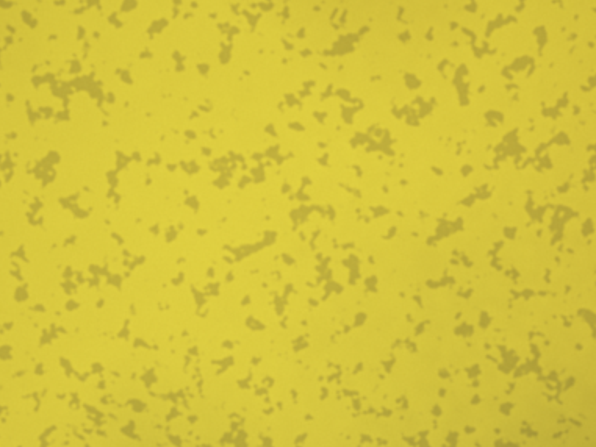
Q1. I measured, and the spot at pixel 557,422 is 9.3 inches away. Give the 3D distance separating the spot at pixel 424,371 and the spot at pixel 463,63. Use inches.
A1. about 3.3 inches

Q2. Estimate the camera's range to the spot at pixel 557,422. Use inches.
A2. 9.3 inches

